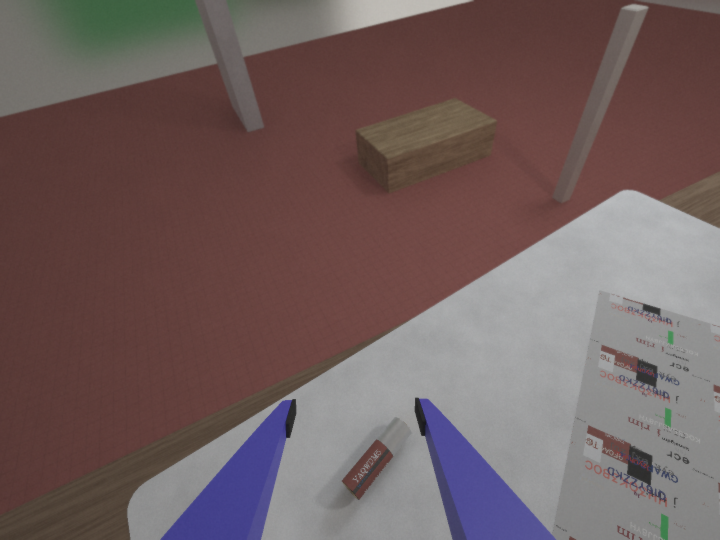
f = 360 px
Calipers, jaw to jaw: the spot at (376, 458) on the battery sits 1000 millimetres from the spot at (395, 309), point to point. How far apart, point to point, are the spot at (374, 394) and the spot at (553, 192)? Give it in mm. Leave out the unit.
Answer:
1574
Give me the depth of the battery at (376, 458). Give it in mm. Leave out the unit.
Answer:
180
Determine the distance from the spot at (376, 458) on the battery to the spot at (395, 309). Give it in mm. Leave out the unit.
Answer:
1000
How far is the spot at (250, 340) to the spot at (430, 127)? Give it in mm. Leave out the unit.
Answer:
1203
